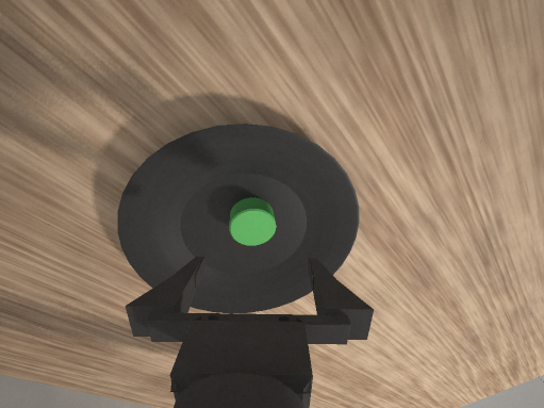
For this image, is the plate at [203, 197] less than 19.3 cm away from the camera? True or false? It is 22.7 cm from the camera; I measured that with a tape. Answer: false
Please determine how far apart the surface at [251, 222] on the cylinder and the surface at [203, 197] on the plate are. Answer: 5.1 cm
